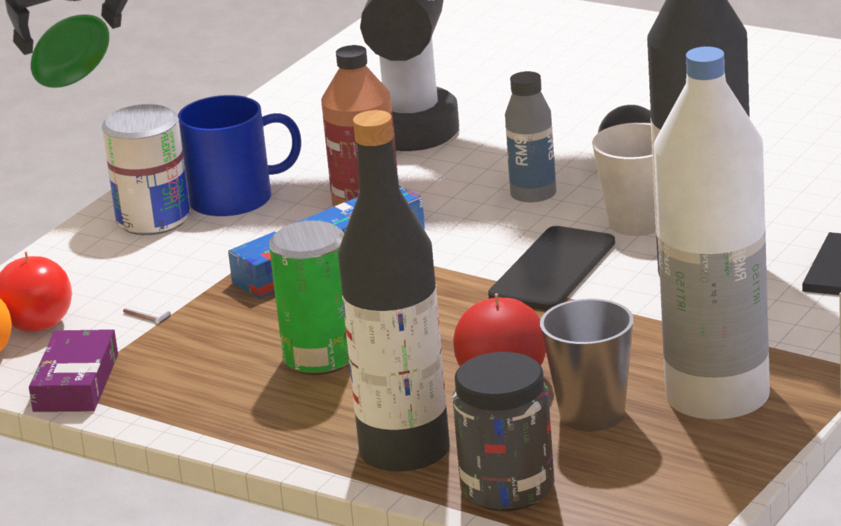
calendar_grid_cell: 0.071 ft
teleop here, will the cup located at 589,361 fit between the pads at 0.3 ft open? Yes.
